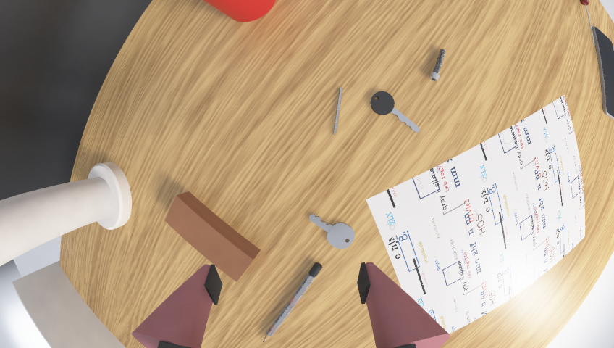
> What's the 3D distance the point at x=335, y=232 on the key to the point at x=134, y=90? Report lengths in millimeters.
~289mm
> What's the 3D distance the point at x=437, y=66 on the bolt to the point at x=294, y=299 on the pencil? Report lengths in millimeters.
Roughly 270mm in a straight line.
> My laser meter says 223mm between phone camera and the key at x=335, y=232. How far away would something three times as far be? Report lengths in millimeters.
It works out to 669mm.
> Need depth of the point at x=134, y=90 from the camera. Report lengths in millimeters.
The depth is 240mm.
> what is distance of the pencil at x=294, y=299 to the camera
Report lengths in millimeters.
That's 232mm.
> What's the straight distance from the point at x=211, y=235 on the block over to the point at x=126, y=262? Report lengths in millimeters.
It comes to 191mm.
